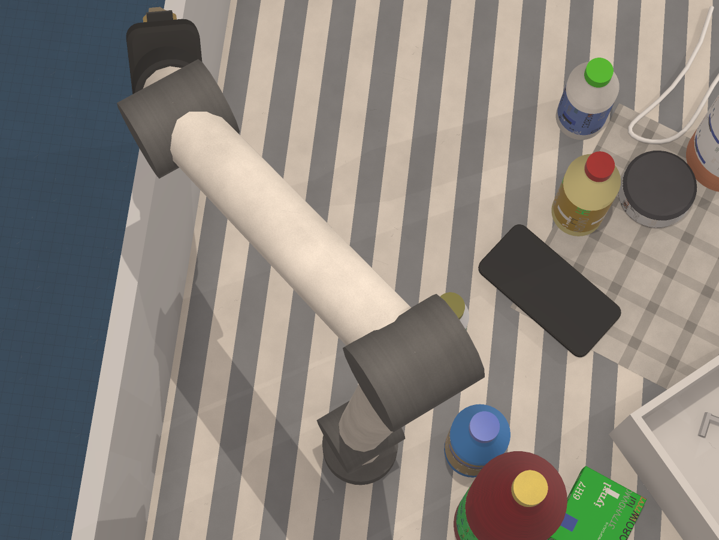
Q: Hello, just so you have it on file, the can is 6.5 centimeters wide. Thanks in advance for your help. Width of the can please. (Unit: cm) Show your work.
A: True size = 6.5 cm (as stated)
So the width is 6.5 cm.
